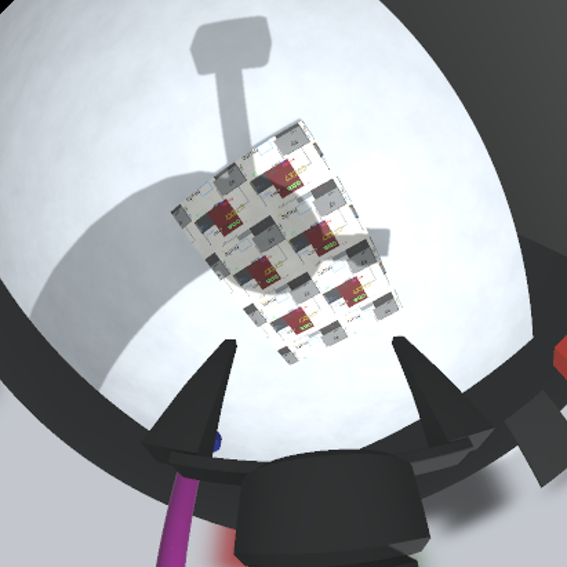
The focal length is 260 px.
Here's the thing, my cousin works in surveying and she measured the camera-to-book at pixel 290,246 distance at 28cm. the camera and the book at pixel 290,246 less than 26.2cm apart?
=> no
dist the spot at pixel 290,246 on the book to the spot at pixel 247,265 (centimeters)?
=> 5.3cm
